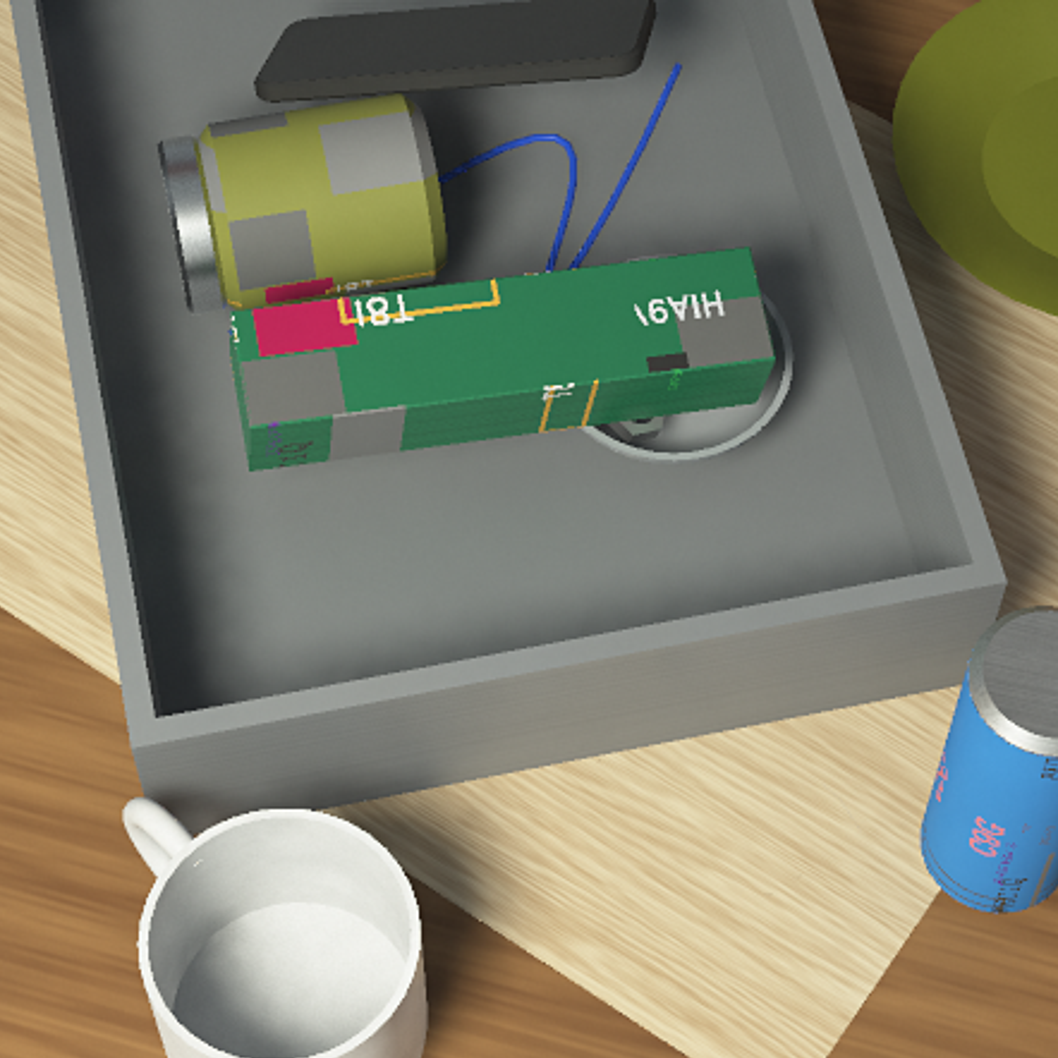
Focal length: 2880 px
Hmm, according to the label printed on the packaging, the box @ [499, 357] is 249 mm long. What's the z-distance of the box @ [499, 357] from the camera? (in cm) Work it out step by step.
Real size ~ 24.9 cm, as given
Edge pixels: (237, 391), (766, 321)
Size in pixels = sqrt((766 - 237)**2 + (391 - 321)**2) = 534 px
Depth = focal length * real size / size in pixels = 2880 * 24.9 / 534 = 134.3 cm
